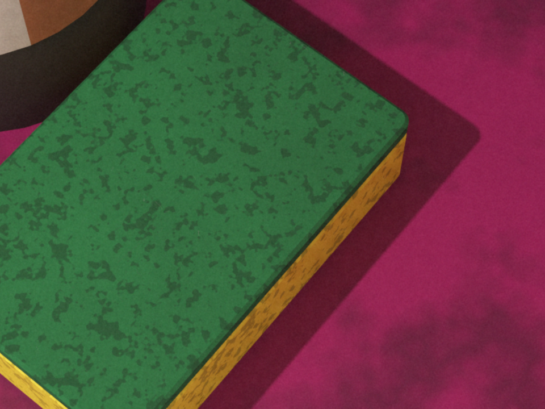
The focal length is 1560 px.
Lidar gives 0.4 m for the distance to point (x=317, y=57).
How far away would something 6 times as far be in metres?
2.4
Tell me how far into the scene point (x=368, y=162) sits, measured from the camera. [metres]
0.387
